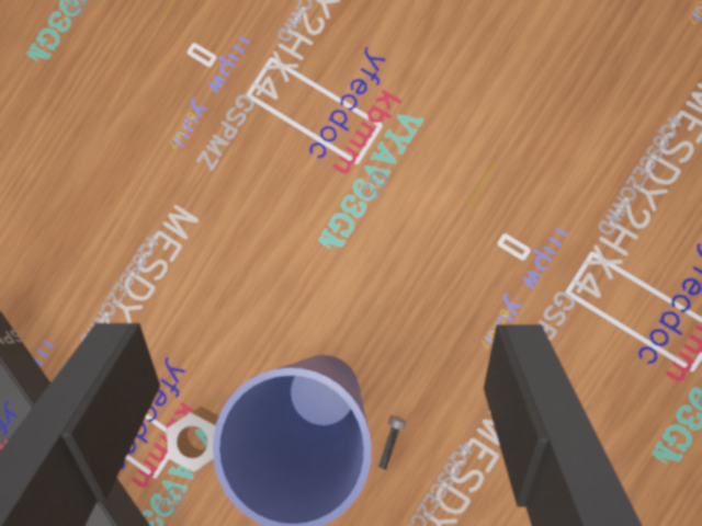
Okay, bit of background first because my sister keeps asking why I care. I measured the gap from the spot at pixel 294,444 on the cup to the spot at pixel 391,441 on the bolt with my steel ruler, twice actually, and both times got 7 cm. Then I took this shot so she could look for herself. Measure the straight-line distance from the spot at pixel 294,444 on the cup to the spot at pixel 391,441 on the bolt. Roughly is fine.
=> The direct distance between the spot at pixel 294,444 on the cup and the spot at pixel 391,441 on the bolt works out to 7 cm.
